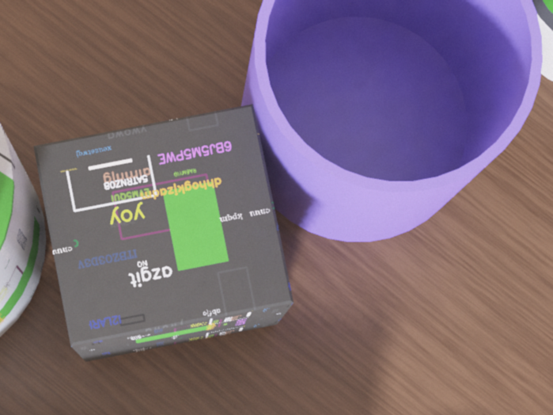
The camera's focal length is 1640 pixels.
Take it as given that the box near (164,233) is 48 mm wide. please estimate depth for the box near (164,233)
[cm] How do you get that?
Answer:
Real span ≈ 4.8 cm (given)
Edges: (54, 254), (274, 212)
Span in the image = sqrt((274 - 54)^2 + (254 - 212)^2) = 224 px
Distance from the camera = focal length * real span / span in the image = 1640 * 4.8 / 224 = 35.1 cm
